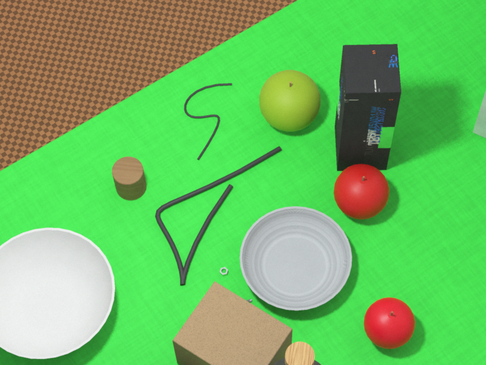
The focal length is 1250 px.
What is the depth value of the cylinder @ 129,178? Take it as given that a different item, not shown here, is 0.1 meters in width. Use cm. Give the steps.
True size ≈ 4.0 cm
Edge pixels: (114, 181), (144, 175)
Size in pixels = sqrt((144 - 114)^2 + (181 - 175)^2) = 31 px
Depth = focal length * true size / size in pixels = 1250 * 4.0 / 31 = 161.3 cm
